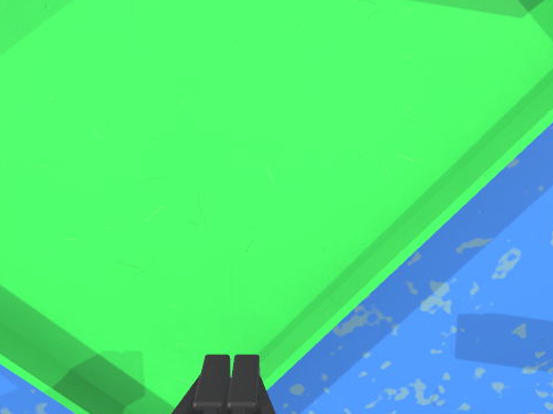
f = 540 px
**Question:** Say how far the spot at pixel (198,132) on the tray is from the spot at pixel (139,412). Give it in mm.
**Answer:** 91

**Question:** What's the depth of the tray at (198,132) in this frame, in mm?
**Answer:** 143

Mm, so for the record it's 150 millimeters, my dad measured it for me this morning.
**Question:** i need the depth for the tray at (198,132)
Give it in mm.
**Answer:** 150

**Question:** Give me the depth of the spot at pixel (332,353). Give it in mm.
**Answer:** 175

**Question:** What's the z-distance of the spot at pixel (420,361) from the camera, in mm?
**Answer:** 177

